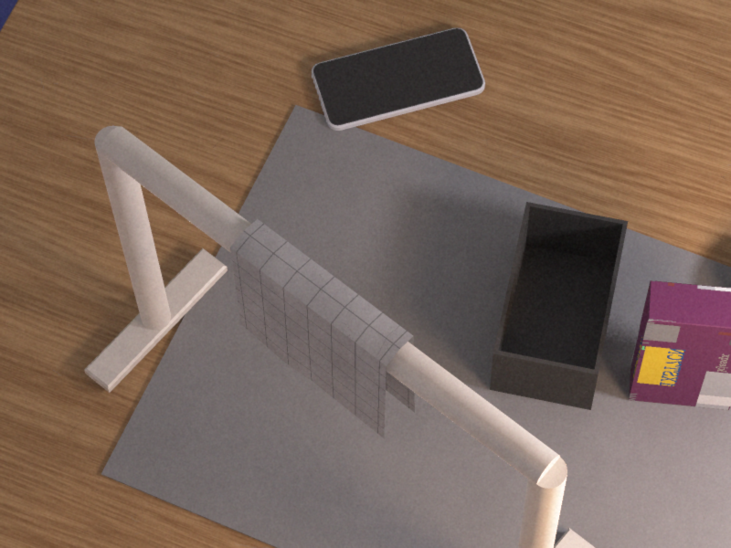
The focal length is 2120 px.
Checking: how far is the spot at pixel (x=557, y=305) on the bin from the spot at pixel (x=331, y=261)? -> It's about 0.21 metres.
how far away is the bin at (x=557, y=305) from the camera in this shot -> About 1.94 metres from the camera.
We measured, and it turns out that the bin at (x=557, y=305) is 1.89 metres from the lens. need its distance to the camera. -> You said it's 1.89 metres.
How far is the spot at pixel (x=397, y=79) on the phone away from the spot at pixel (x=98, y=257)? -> 0.33 metres
